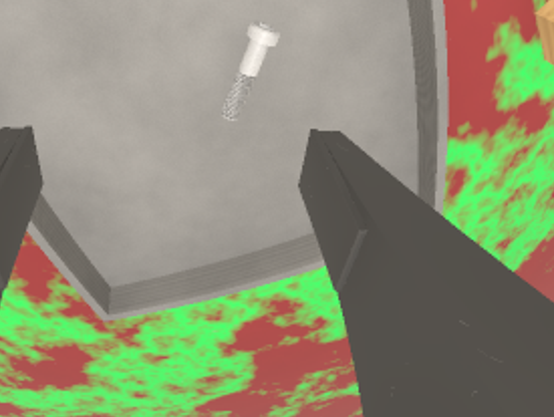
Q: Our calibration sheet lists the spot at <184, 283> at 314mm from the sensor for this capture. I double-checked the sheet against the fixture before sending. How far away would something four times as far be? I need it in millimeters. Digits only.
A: 1256
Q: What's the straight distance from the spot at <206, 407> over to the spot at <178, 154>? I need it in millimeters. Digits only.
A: 430
